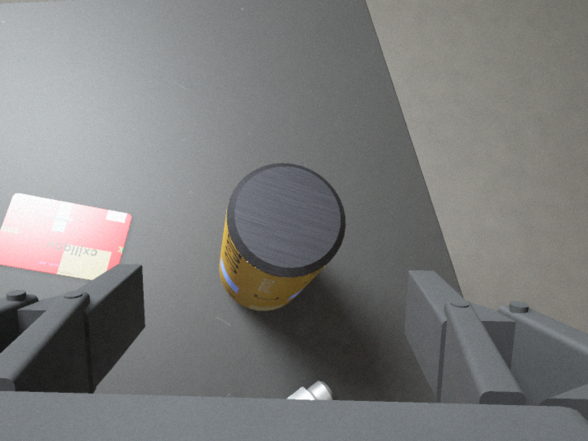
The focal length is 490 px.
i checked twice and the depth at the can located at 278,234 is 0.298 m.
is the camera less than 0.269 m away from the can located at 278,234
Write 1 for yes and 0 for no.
0

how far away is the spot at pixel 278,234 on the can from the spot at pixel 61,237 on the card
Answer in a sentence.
Taking depth into account, the spot at pixel 61,237 on the card and the spot at pixel 278,234 on the can are 0.218 m apart.

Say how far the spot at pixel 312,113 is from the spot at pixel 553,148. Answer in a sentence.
In the real scene, the spot at pixel 312,113 and the spot at pixel 553,148 are separated by 1.638 m, point to point.

